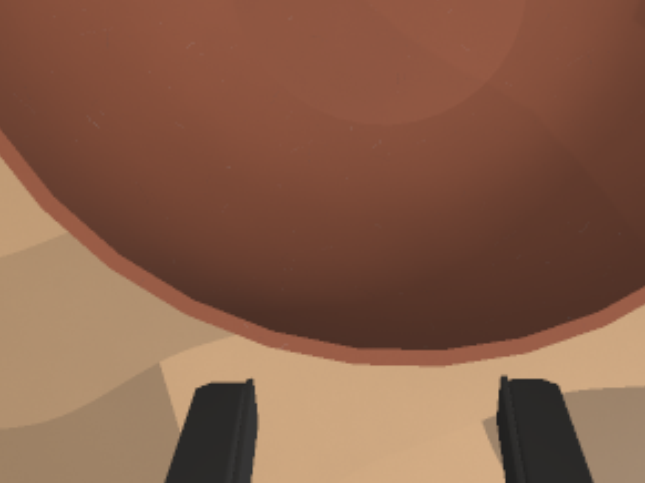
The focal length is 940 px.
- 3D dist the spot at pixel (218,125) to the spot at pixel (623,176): 10 cm.
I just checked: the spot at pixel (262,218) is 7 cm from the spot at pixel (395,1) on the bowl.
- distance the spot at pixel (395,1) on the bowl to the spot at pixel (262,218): 7 cm.
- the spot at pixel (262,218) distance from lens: 22 cm.
